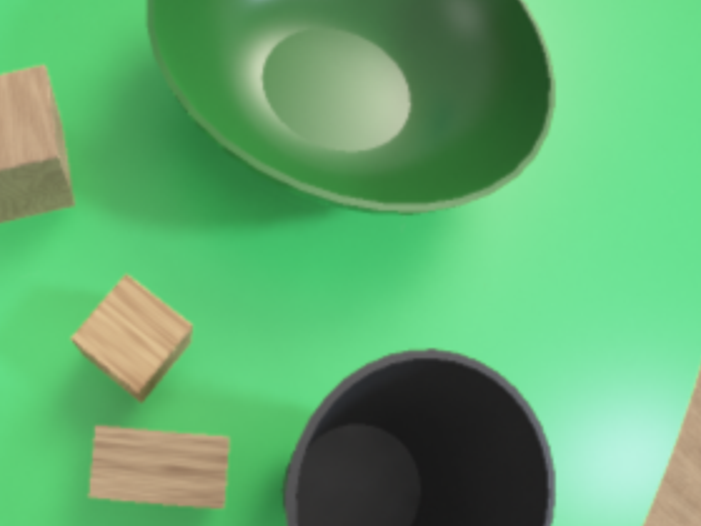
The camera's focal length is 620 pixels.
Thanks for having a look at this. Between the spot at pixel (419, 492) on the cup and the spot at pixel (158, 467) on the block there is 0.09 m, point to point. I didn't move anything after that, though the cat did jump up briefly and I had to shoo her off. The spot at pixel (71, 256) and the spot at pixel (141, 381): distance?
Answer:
About 0.061 m
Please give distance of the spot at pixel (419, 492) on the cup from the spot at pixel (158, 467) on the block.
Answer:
0.09 m
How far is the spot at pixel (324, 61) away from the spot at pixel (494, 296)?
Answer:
About 0.117 m
